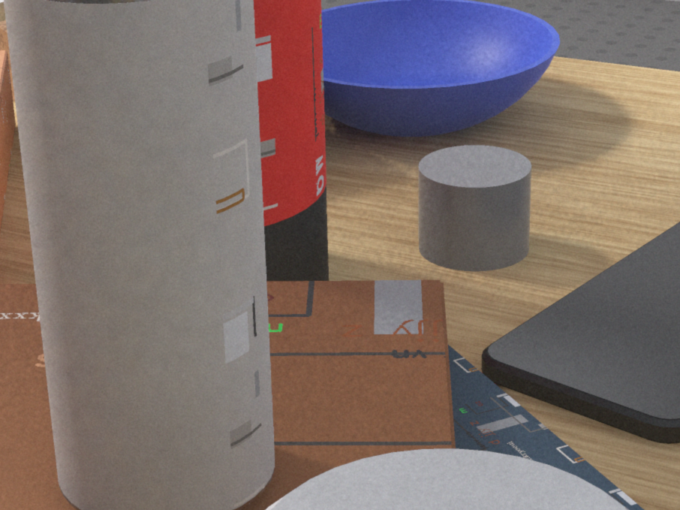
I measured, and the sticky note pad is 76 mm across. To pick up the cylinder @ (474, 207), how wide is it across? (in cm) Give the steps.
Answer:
Distance from the camera ~ 59.9 cm
Opposite edges: (419, 208), (530, 208)
Size in the image = 530 - 419 = 111 px
Focal length ~ 1660 px
Physical size = distance from the camera * size in the image / focal length = 59.9 * 111 / 1660 = 4.0 cm
